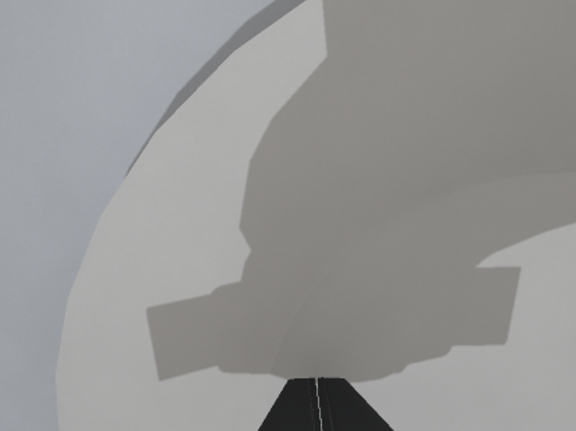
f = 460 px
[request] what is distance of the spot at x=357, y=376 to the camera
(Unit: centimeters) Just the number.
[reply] 13.6
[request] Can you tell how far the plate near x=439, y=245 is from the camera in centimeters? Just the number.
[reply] 12.3
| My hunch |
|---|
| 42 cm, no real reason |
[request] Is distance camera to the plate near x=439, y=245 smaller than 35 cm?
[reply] yes
